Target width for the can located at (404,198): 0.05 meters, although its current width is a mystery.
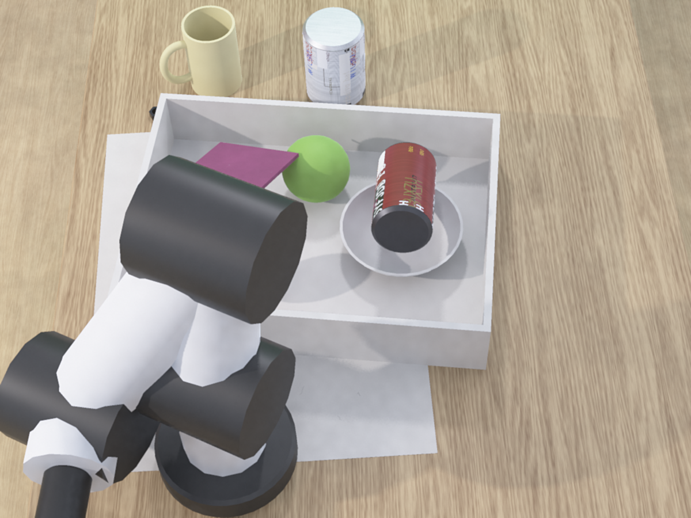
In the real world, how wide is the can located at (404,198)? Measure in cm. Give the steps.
Depth ≈ 133.8 cm
Edges: (374, 195), (434, 199)
Apparent span = √((434 - 374)² + (199 - 195)²) = 60 px
Focal length ≈ 1240 px
True span = depth × apparent span / focal length = 133.8 × 60 / 1240 = 6.5 cm
